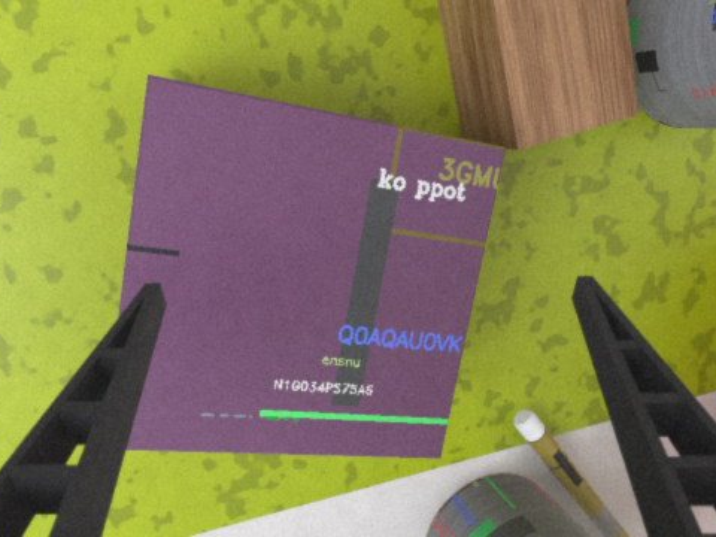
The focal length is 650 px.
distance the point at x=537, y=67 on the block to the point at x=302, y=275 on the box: 4.2 inches
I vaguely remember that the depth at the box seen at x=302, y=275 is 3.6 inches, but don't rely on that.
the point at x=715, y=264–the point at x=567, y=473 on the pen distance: 4.7 inches
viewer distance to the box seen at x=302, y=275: 7.3 inches
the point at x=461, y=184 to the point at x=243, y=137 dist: 2.6 inches
